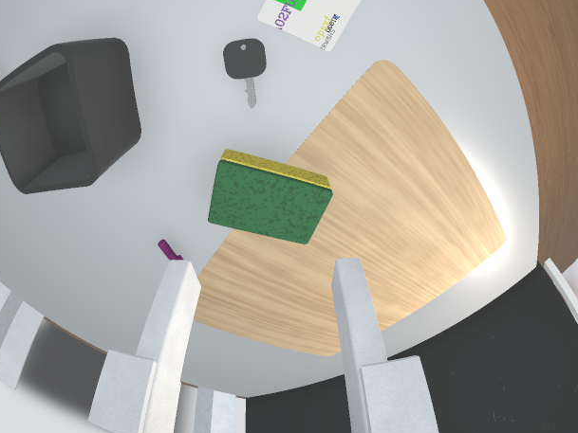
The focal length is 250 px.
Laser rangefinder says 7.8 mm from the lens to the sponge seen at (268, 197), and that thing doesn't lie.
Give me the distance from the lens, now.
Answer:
About 178 mm, going by the photo. Is 7.8 mm a typo?
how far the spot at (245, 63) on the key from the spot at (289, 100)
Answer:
approx. 41 mm
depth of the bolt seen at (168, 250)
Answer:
approx. 232 mm
